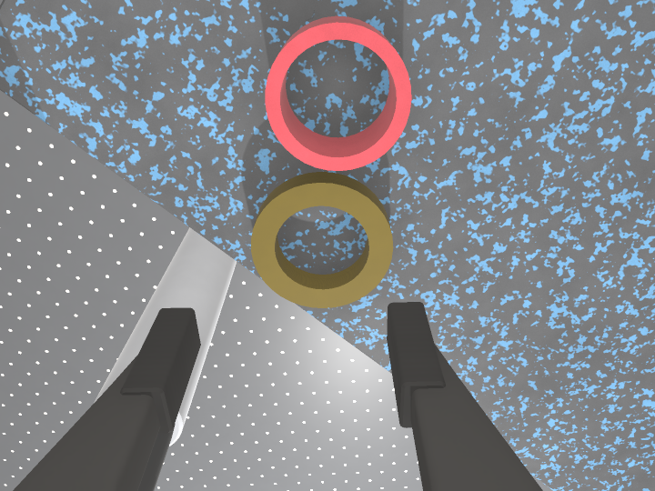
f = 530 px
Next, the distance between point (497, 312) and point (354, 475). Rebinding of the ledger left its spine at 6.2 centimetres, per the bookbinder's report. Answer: Approximately 115.2 centimetres.
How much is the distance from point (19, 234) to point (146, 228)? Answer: Approximately 27.5 centimetres.
